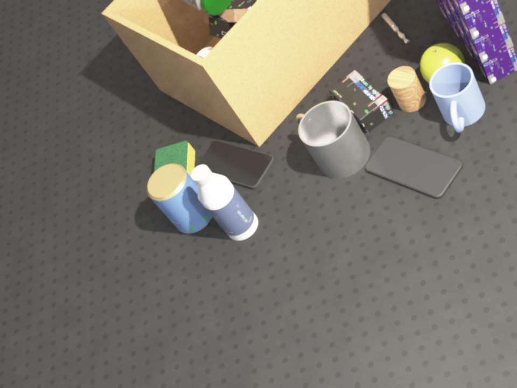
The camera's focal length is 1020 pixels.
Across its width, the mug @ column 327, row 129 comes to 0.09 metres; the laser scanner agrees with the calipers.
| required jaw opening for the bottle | 0.06 metres |
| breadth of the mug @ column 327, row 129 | 0.09 metres |
